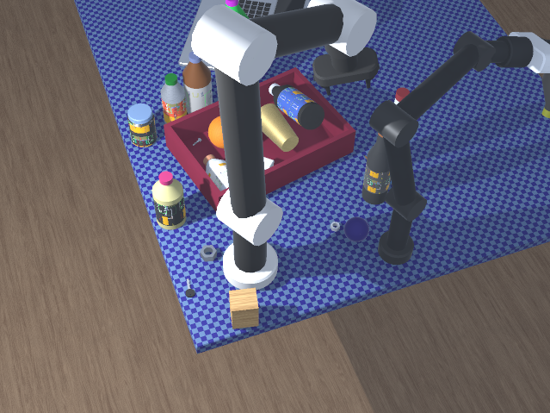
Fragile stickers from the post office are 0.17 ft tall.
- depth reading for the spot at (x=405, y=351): 8.3 ft
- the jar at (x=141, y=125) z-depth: 6.6 ft
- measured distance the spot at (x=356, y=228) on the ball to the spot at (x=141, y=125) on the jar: 1.9 ft
